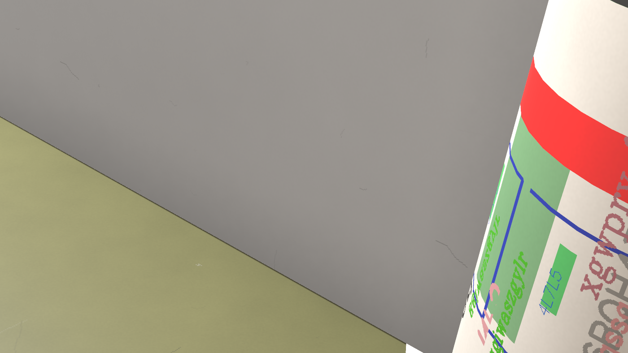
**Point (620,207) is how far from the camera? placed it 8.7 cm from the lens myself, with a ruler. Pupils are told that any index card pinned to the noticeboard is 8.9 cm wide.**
That's 8.7 cm.

